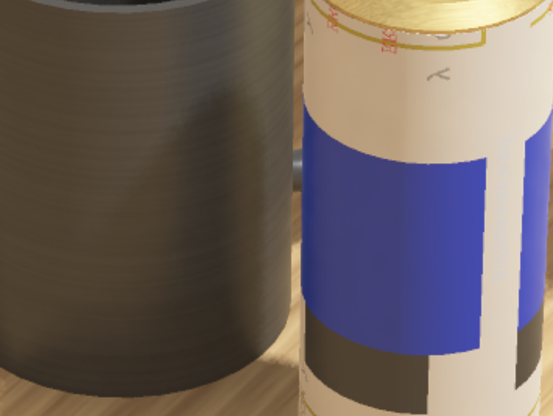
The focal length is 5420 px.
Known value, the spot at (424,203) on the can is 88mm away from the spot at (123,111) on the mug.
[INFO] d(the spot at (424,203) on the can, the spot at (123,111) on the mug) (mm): 88
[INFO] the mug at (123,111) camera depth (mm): 1277
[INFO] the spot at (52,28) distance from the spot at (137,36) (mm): 20
